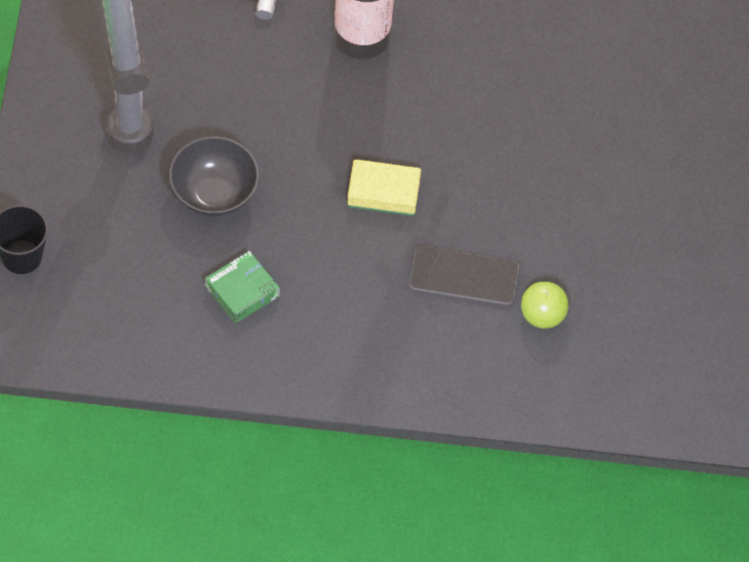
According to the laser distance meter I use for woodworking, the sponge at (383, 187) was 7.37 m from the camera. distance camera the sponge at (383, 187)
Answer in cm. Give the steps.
Distance = 737.0 cm (from the question)
Answer: 737.0 cm
